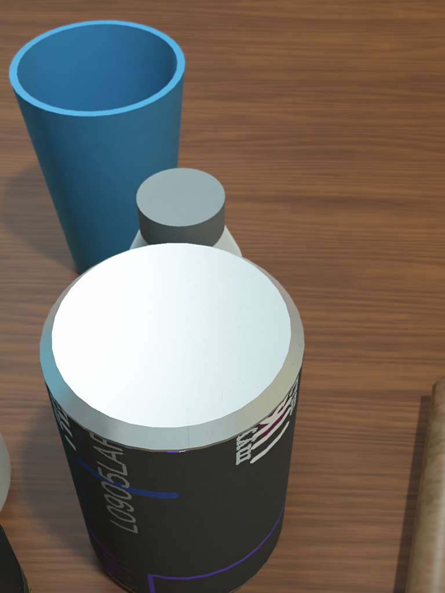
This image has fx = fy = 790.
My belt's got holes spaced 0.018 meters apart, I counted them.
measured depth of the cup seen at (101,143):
0.304 meters
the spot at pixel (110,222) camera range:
0.34 meters
